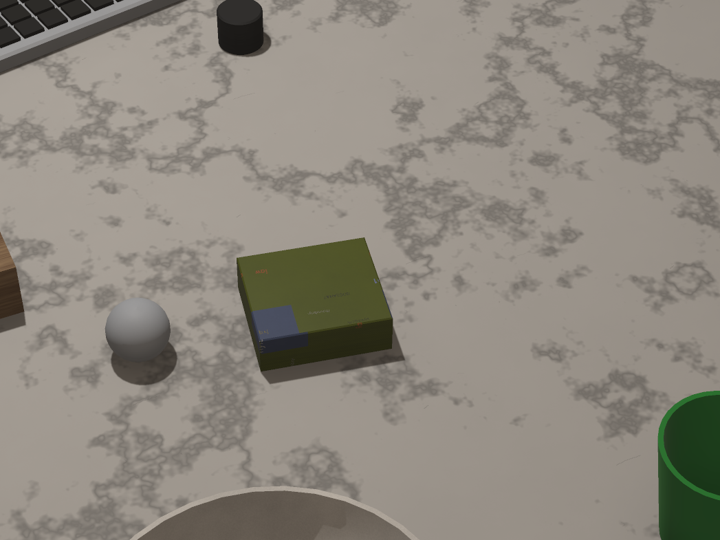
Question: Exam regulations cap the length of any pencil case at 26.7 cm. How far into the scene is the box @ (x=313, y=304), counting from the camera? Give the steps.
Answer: Physical size ≈ 8.4 cm
Opposite edges: (245, 315), (383, 291)
Size in the image = √((383 - 245)² + (315 - 291)²) = 140 px
Focal length ≈ 1700 px
Distance from the camera = focal length · physical size / size in the image = 1700 · 8.4 / 140 = 102.0 cm
